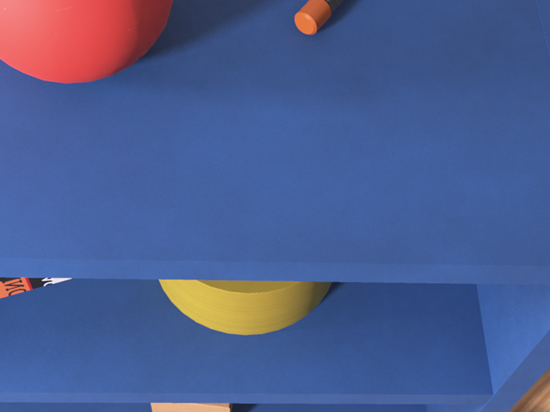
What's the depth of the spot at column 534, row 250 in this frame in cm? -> 29.6 cm
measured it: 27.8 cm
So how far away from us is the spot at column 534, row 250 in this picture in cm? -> 27.8 cm
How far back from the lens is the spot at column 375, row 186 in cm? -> 28.8 cm
